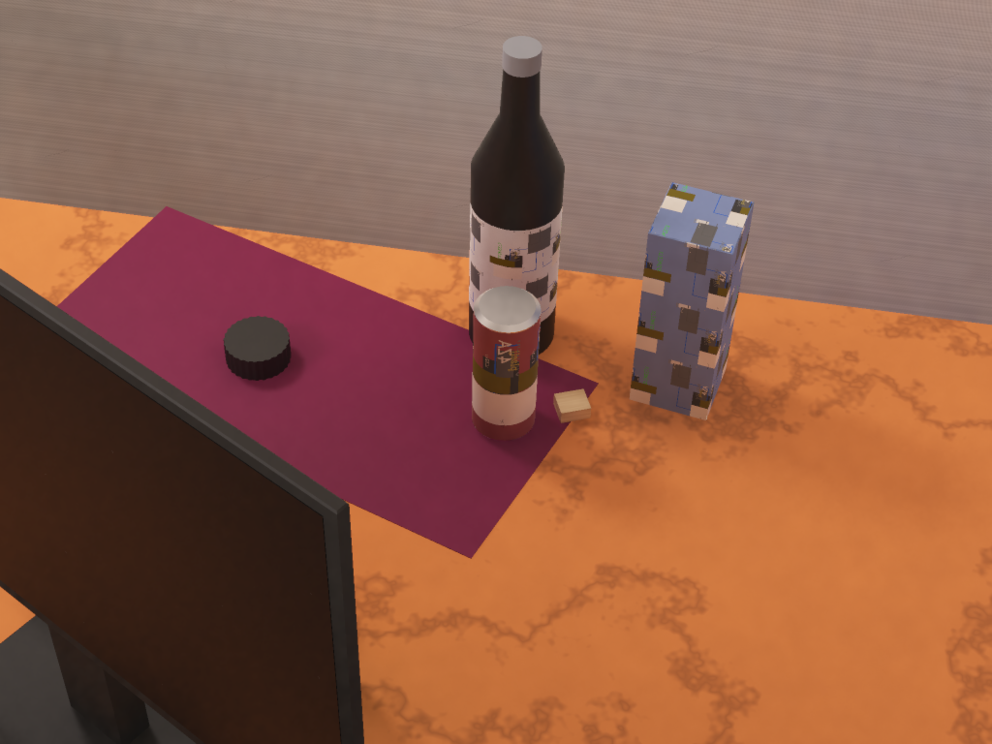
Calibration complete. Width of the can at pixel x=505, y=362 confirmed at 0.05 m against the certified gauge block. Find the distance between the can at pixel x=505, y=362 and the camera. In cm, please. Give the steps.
Physical size ≈ 5.0 cm (from the question)
Edge pixels: (472, 362), (536, 364)
Size in pixels = √((536 - 472)² + (364 - 362)²) = 64 px
Focal length ≈ 1690 px
Distance from the camera = focal length · physical size / size in pixels = 1690 · 5.0 / 64 = 132.0 cm
